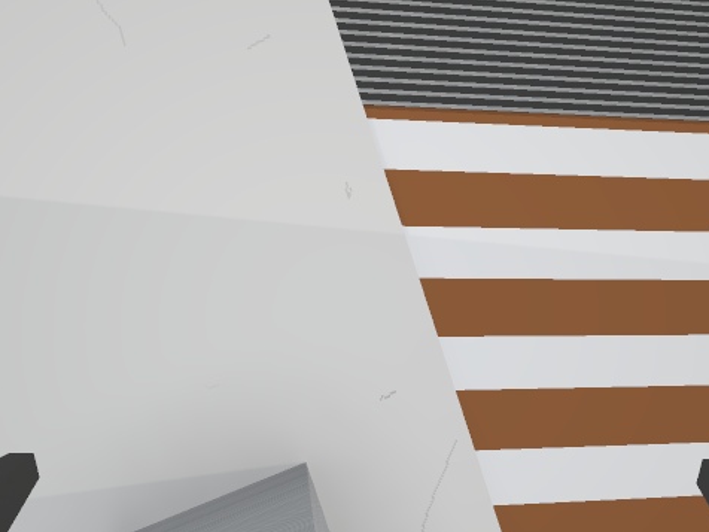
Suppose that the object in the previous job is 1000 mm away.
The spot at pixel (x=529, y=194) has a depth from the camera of 183 mm.
